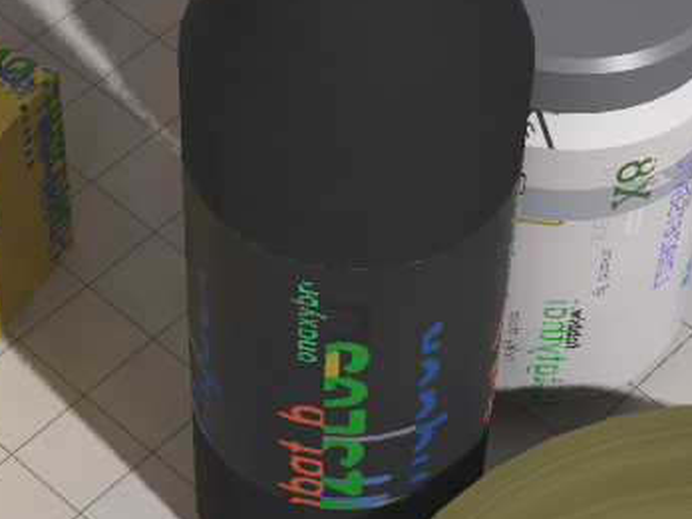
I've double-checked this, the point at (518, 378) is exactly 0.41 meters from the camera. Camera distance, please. 0.41 meters
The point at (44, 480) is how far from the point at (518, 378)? 0.079 meters
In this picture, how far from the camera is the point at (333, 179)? 0.312 meters
